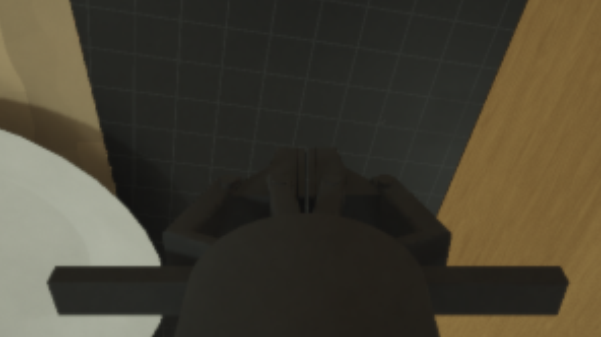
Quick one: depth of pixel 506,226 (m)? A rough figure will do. approximately 1.49 meters
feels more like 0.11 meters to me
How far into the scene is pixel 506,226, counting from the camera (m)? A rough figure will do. approximately 1.49 meters
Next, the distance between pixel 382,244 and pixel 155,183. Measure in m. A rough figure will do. approximately 0.18 meters
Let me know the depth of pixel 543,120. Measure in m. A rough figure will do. approximately 1.26 meters
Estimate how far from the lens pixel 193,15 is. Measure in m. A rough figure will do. approximately 0.21 meters
